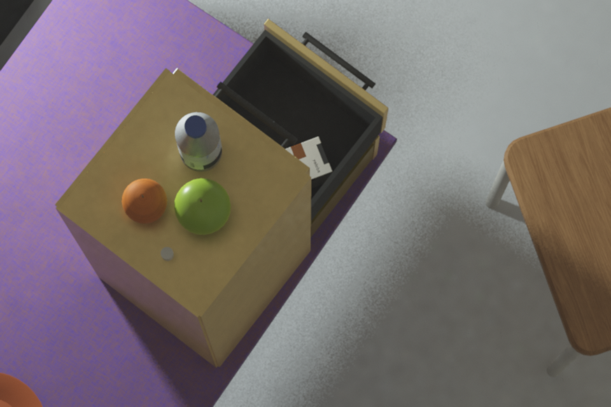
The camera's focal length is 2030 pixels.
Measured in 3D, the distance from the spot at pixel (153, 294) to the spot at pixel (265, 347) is 1.2 m.
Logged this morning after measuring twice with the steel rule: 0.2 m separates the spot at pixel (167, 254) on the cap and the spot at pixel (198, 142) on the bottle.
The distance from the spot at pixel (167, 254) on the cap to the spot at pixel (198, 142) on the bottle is 0.2 m.
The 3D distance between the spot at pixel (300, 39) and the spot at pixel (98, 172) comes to 1.7 m.
